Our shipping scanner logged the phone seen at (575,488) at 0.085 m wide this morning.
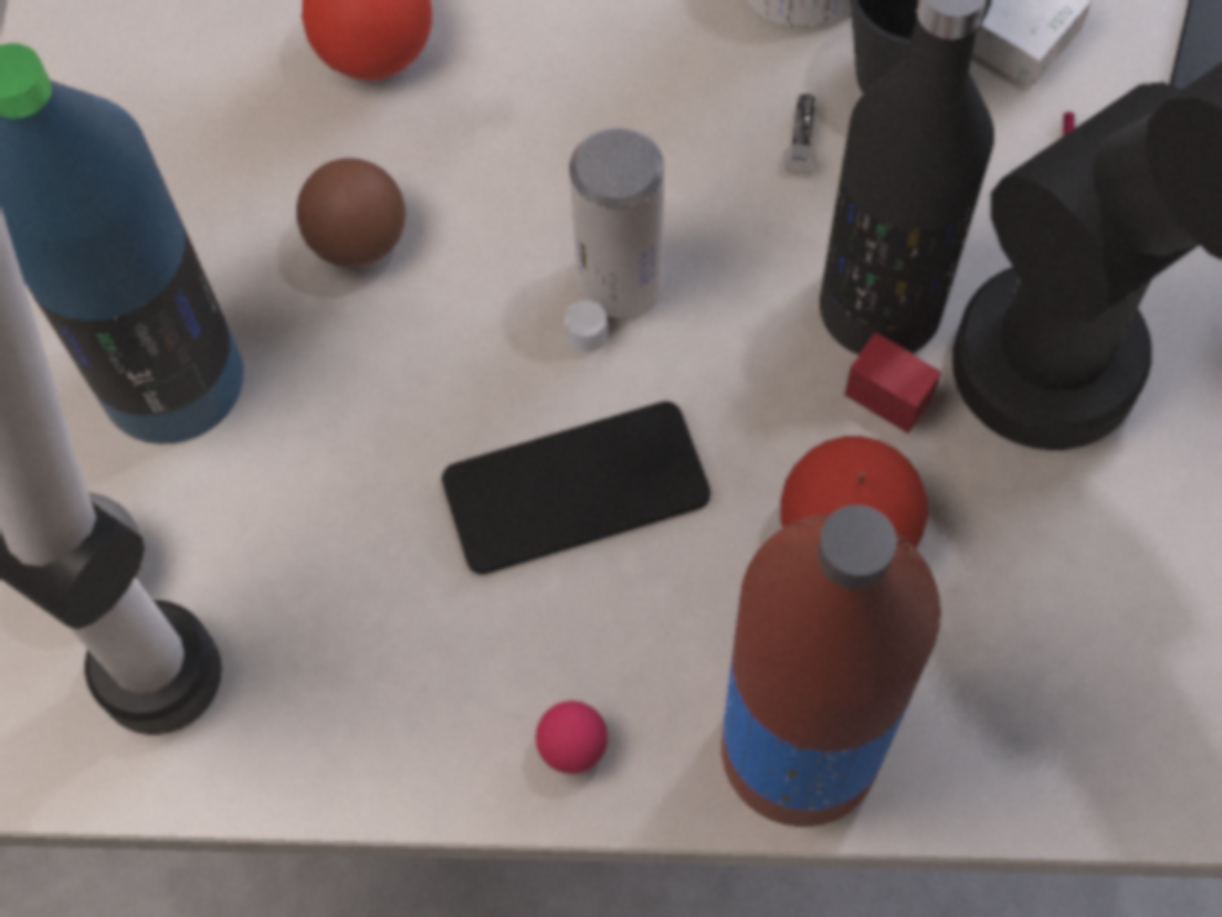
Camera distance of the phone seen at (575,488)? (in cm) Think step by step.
Physical span ≈ 8.5 cm (from the question)
Opposite edges: (559, 432), (593, 542)
Span in the image = sqrt((593 - 559)^2 + (542 - 432)^2) = 115 px
Focal length ≈ 1840 px
Distance from the camera = focal length * physical span / span in the image = 1840 * 8.5 / 115 = 136.0 cm
